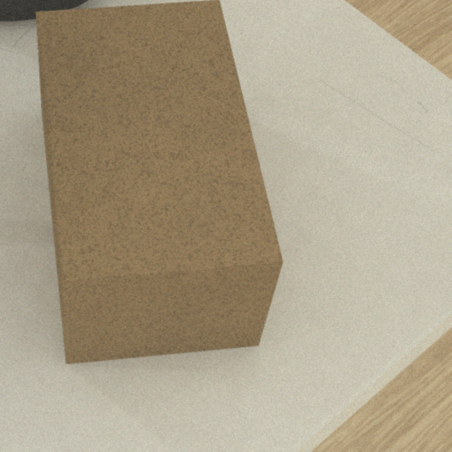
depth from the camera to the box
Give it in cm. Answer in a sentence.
The box sits about 40.2 cm away.
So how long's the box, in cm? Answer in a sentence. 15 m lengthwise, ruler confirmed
I think there's been a mix-up: it looks like 15.2 cm, not 15 m.
